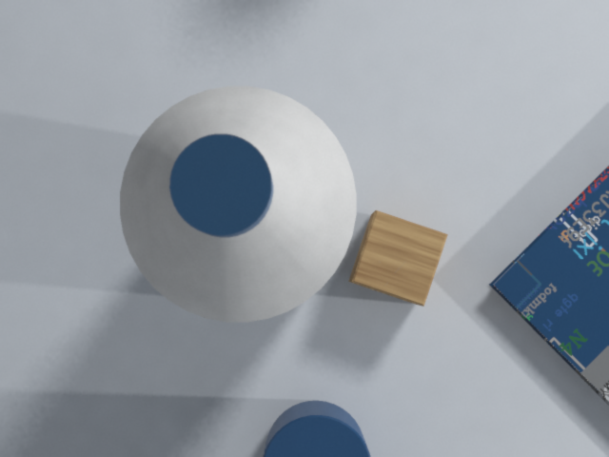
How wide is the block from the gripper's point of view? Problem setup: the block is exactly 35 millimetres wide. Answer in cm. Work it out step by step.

Actual size = 3.5 cm (your figure)
So the width is 3.5 cm.
